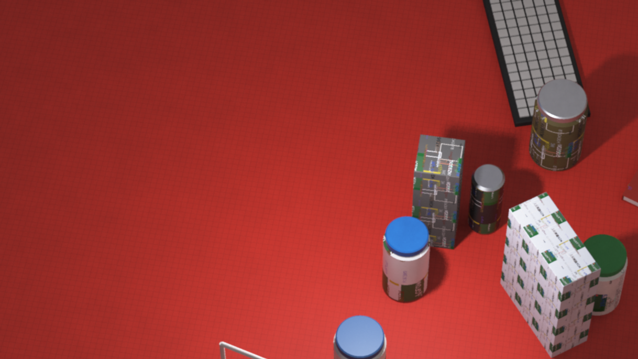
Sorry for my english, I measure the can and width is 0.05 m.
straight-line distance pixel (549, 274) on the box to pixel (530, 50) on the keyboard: 0.58 m.
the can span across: 0.05 m.
